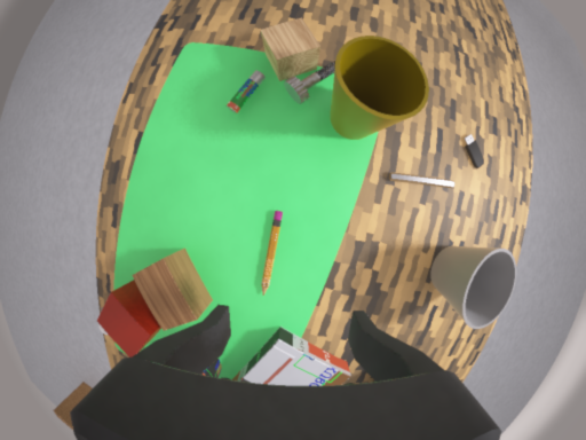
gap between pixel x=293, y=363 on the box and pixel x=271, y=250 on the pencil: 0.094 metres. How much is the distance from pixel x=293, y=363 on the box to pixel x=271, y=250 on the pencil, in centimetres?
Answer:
9.4 cm
